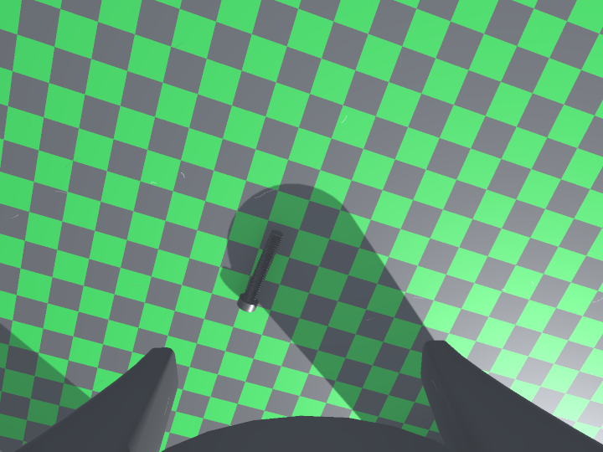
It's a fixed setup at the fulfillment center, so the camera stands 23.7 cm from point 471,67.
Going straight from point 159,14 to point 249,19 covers 4 cm.
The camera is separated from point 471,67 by 23.7 cm.
